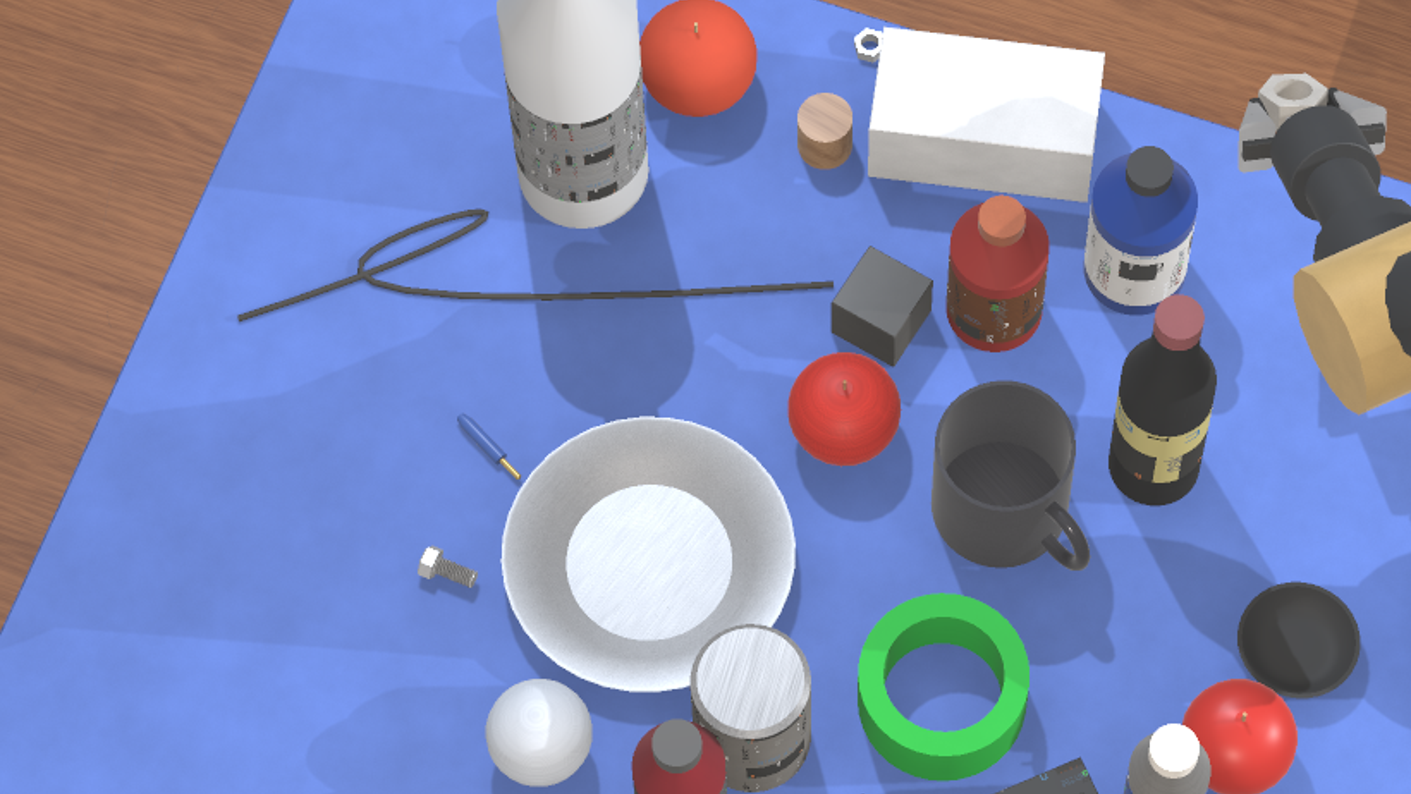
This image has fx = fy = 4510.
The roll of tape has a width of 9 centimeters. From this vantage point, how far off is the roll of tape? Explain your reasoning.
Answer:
Physical size = 9.0 cm, as given
Edges: (858, 687), (1028, 687)
Size in pixels = 1028 - 858 = 170 px
Distance from the camera = focal length * physical size / size in pixels = 4510 * 9.0 / 170 = 238.8 cm
